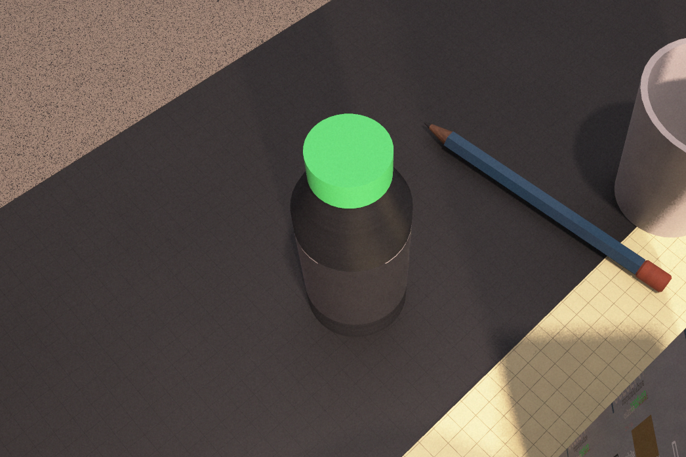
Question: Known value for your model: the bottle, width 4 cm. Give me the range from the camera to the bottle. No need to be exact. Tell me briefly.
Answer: The depth is 23 cm.

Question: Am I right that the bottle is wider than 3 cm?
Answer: yes

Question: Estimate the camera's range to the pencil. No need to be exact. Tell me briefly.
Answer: That's 33 cm.

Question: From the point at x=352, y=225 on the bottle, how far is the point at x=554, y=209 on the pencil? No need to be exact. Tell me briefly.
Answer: I get 13 cm.

